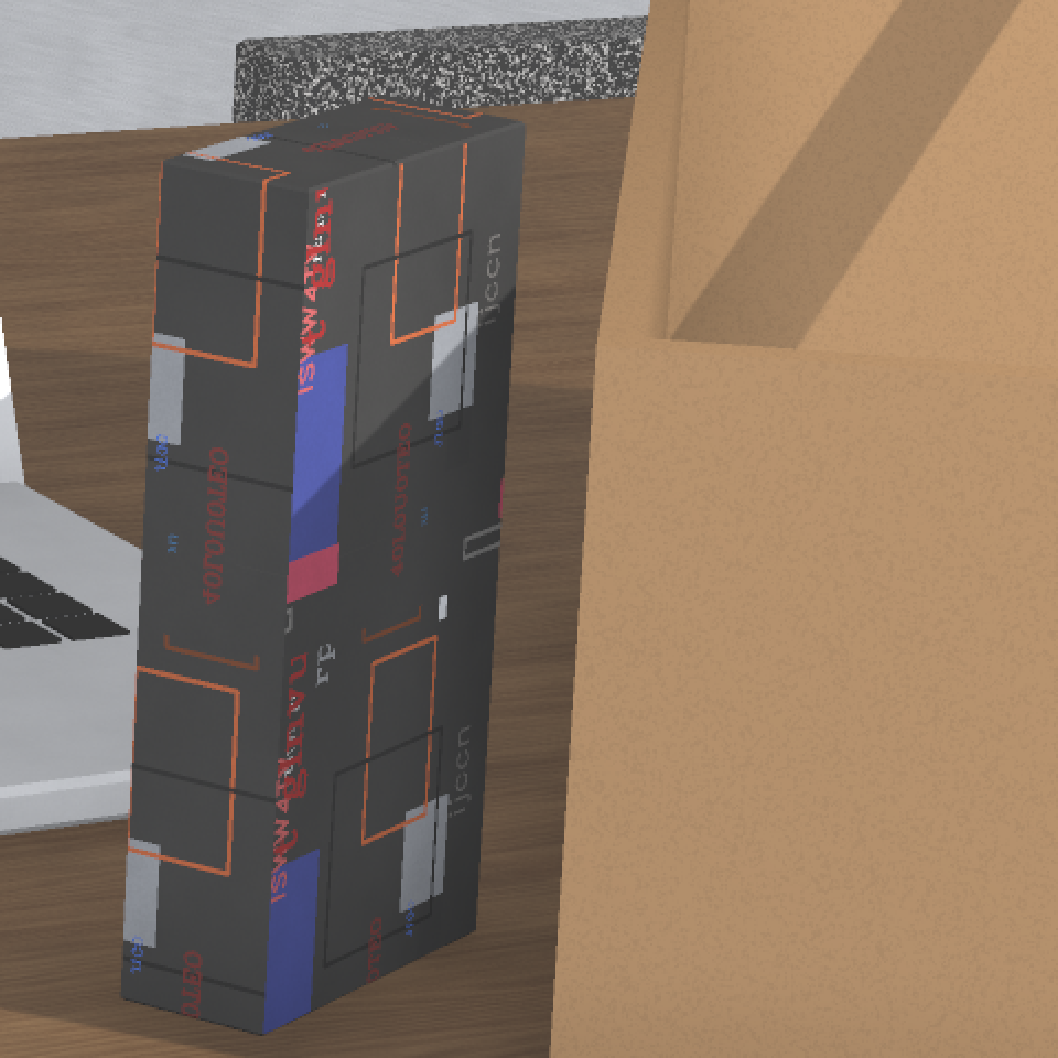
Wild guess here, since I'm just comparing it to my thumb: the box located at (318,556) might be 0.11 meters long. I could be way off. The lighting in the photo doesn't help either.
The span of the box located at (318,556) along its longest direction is 0.2 meters.
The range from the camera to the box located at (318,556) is 1.58 meters.
